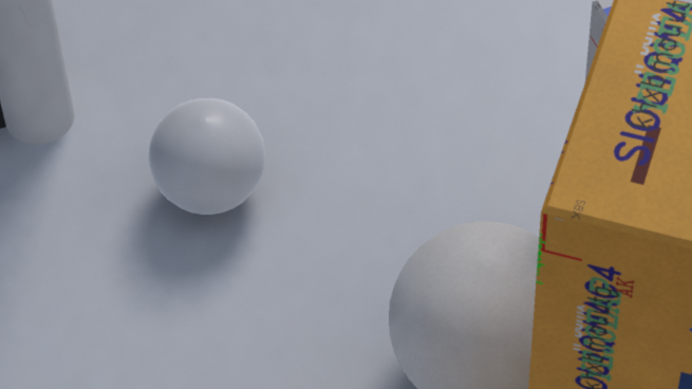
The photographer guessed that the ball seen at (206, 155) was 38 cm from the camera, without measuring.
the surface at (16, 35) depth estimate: 52 cm
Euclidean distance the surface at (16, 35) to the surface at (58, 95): 3 cm
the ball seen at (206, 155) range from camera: 52 cm
